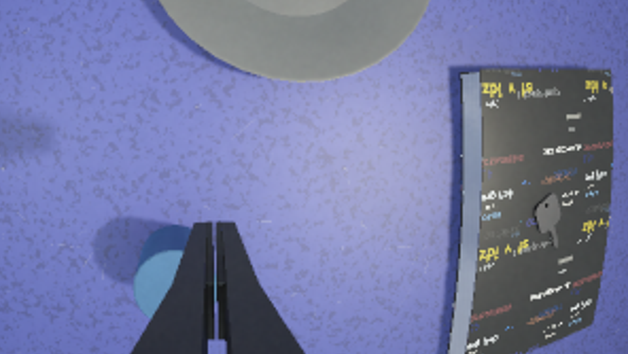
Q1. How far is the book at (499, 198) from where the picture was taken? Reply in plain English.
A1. The book at (499, 198) has a depth from the camera of 0.339 m.

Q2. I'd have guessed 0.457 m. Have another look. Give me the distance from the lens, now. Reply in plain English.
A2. The book at (499, 198) has a depth from the camera of 0.339 m.

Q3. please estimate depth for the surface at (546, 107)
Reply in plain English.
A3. The camera sees the surface at (546, 107) at a depth of 0.344 m.

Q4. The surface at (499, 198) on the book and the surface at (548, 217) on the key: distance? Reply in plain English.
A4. A string stretched from the surface at (499, 198) on the book to the surface at (548, 217) on the key would measure 0.059 m.

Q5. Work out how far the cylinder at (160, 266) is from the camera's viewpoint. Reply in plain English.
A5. The z-distance from the camera to the cylinder at (160, 266) is 0.242 m.

